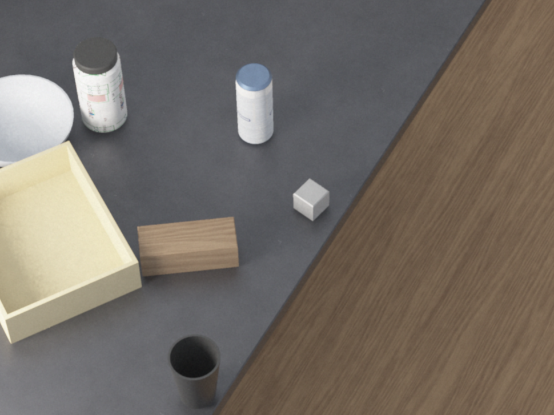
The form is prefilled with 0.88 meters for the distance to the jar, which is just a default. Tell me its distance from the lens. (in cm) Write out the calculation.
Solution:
Real span ≈ 6.7 cm
Opposite edges: (77, 88), (122, 80)
Span in pixels = √((122 - 77)² + (88 - 80)²) = 46 px
Focal length ≈ 1710 px
Distance from the camera = focal length · real span / span in pixels = 1710 · 6.7 / 46 = 249.1 cm
